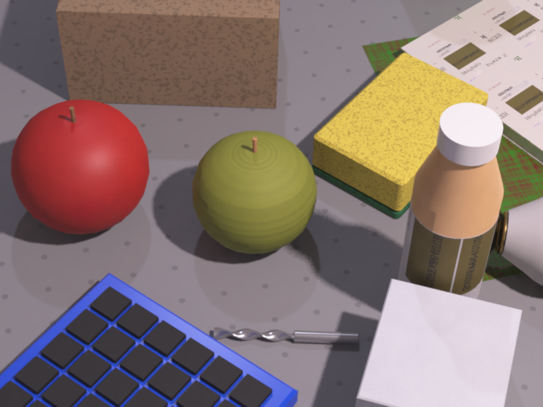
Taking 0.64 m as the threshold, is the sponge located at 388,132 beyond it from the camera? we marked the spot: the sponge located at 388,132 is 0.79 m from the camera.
yes

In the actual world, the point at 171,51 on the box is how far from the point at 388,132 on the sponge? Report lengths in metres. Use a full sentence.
Going straight from the point at 171,51 on the box to the point at 388,132 on the sponge covers 0.17 m.

